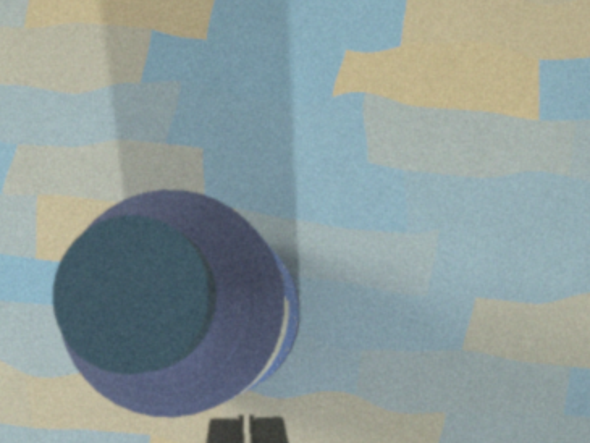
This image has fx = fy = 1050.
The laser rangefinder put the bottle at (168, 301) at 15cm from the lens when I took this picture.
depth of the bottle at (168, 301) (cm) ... 15
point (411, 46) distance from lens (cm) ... 26.2
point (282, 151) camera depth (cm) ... 26.1
